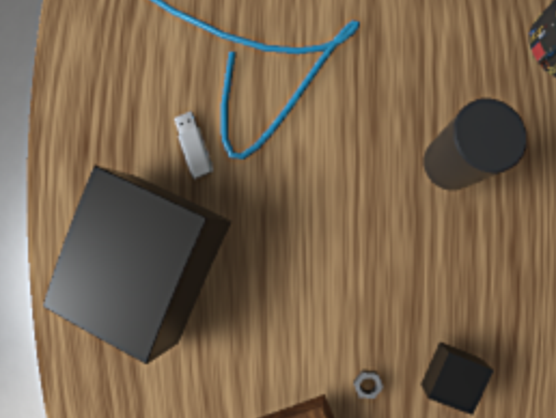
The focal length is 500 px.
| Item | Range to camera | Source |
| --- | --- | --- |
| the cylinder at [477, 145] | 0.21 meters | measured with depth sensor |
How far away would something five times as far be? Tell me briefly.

That would be 1.05 meters.

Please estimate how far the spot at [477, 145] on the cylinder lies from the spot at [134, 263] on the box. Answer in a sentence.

The direct distance between the spot at [477, 145] on the cylinder and the spot at [134, 263] on the box works out to 0.185 meters.

